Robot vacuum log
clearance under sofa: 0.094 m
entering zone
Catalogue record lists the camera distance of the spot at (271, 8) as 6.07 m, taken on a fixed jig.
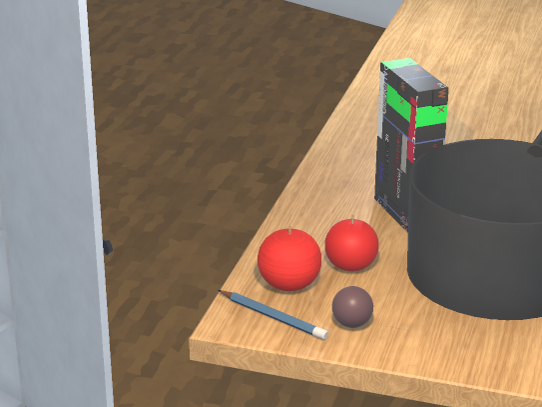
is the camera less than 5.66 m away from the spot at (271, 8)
no
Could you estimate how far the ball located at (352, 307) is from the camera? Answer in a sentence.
The camera is separated from the ball located at (352, 307) by 1.63 m.
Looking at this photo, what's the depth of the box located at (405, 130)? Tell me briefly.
The box located at (405, 130) sits 1.82 m from the camera.
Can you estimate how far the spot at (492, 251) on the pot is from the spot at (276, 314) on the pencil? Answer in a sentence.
The distance from the spot at (276, 314) on the pencil to the spot at (492, 251) on the pot is 0.28 m.
